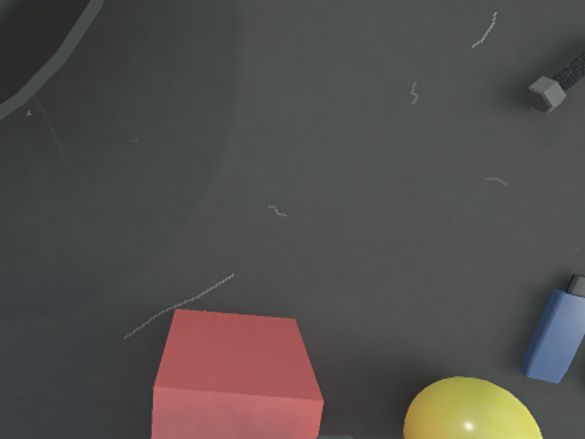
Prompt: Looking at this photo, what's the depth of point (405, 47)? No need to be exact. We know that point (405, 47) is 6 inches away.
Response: 6 inches, going by the figure you gave.

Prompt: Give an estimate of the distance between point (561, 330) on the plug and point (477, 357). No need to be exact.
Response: I get 1 inch.

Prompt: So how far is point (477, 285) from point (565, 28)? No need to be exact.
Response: I get 3 inches.

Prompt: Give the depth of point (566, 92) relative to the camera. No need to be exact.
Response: 6 inches.

